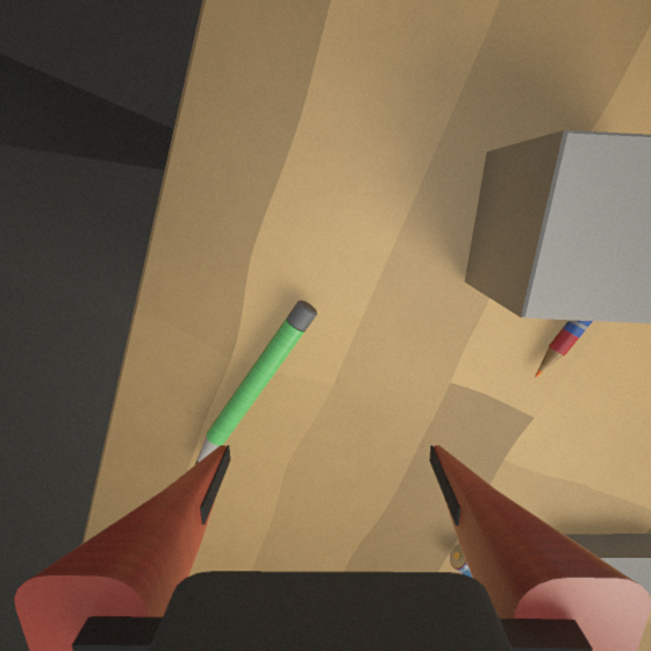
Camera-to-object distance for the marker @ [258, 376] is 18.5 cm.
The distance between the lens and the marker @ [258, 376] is 18.5 cm.
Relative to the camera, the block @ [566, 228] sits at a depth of 11.6 cm.
